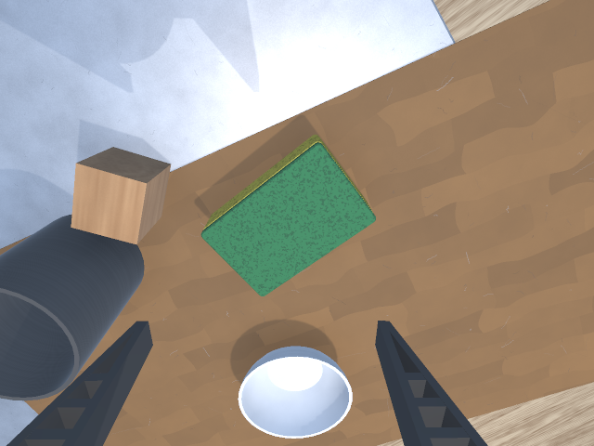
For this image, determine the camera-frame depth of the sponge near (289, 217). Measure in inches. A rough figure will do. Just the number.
10
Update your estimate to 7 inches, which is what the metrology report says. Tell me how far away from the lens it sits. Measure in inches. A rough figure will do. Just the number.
7
